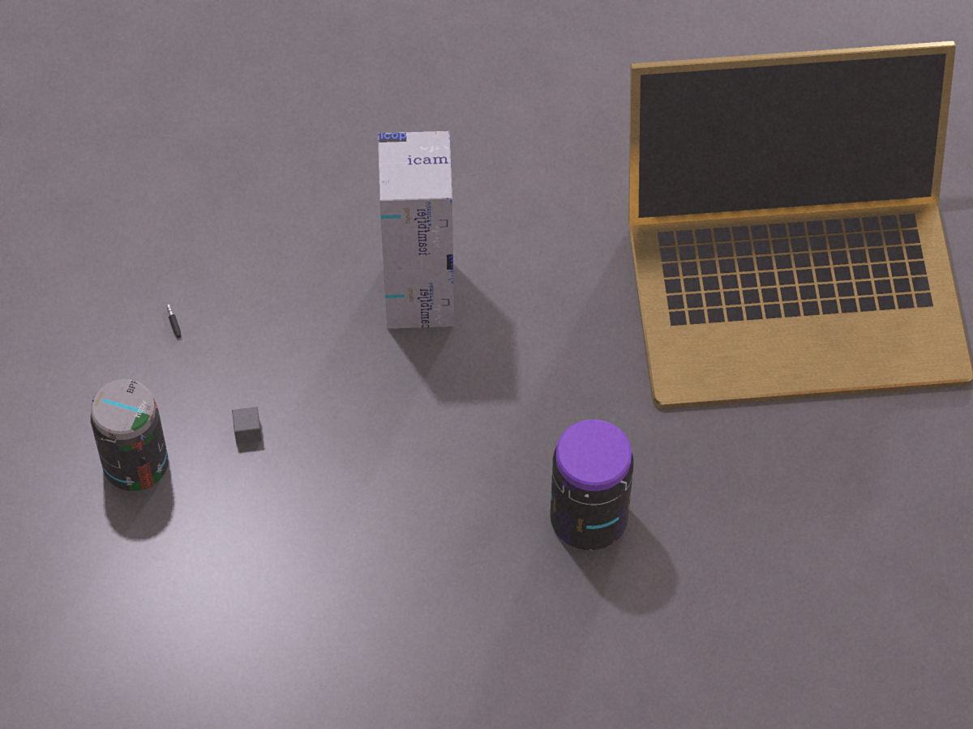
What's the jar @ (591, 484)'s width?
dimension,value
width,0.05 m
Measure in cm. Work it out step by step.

True span = 5.0 cm (given)
So the width is 5.0 cm.
